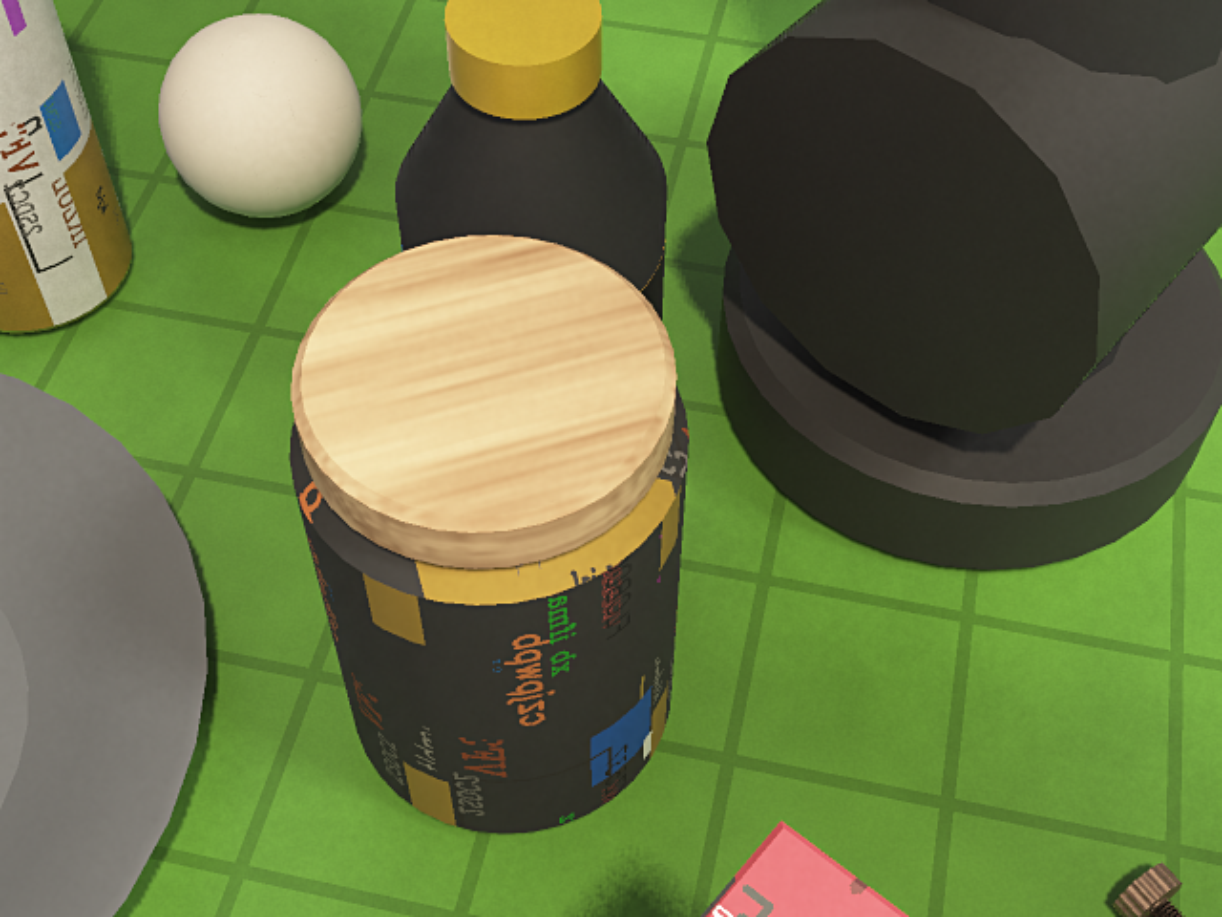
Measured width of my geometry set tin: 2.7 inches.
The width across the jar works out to 2.7 inches.
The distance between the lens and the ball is 17.4 inches.
